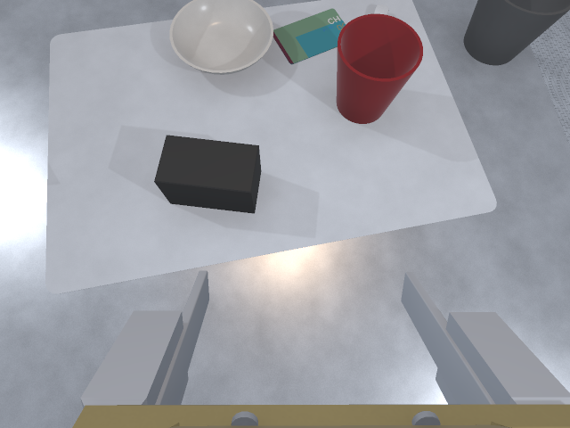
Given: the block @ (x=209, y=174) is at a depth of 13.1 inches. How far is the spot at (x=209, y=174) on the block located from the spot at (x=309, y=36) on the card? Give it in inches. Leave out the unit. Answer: 9.8
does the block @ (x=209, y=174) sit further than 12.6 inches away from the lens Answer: Yes.
